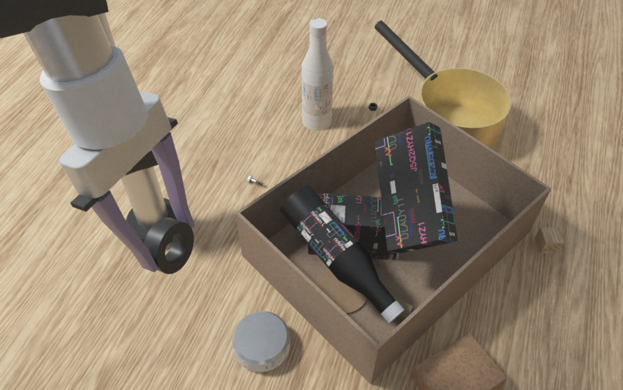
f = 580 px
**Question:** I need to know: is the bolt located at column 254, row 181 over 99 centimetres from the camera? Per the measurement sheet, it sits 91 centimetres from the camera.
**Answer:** No

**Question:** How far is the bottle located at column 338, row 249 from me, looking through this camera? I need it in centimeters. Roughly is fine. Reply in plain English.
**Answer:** The depth is 70 centimetres.

